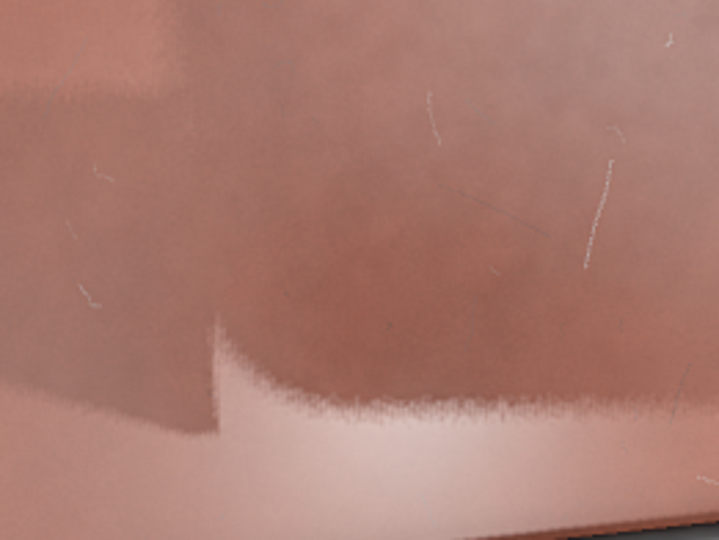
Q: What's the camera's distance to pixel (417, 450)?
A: around 0.221 m
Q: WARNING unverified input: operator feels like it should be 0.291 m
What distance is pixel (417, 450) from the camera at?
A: around 0.221 m
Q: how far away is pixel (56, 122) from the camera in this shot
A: around 0.214 m
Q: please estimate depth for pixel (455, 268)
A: around 0.213 m
